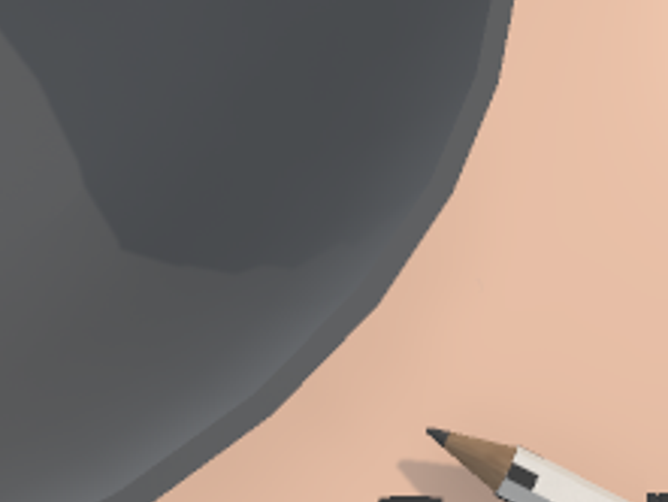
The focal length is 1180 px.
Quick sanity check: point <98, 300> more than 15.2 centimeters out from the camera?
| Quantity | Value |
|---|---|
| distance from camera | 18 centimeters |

Yes

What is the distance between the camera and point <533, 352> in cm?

About 19.2 centimeters

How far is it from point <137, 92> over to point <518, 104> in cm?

About 6.5 centimeters

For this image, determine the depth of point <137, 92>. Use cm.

About 19.9 centimeters

